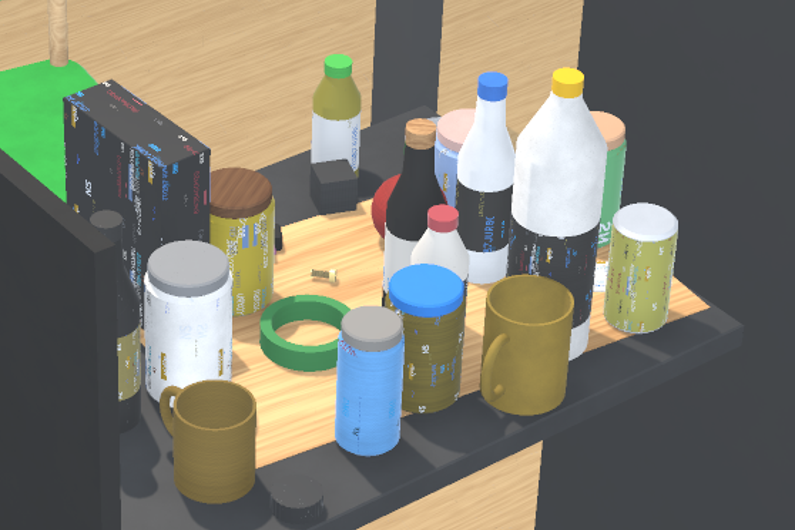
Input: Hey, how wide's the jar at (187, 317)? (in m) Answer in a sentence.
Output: Measured across, the jar at (187, 317) comes to 0.08 m.
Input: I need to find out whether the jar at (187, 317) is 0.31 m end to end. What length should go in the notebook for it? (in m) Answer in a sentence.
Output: The span of the jar at (187, 317) along its longest direction is 0.14 m.
